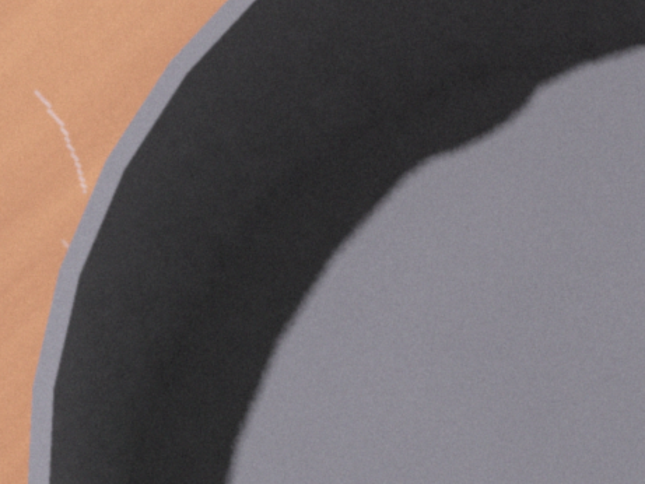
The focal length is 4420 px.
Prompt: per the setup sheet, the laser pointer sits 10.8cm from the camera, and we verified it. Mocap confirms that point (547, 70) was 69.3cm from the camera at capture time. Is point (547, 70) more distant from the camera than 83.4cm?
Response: no

